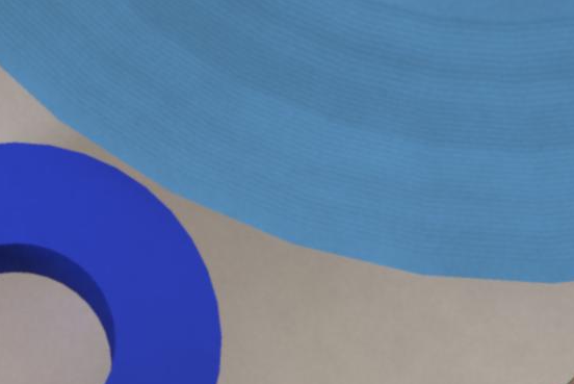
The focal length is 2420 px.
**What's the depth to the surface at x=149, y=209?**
About 39.8 cm from the camera.

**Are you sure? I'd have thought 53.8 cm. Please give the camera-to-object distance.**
It's 39.8 cm away.

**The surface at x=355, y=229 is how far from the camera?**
Close to 39.8 cm.

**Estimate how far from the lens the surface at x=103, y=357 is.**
Its depth is about 40.9 cm.

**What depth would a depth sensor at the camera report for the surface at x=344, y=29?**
Around 42.3 cm.

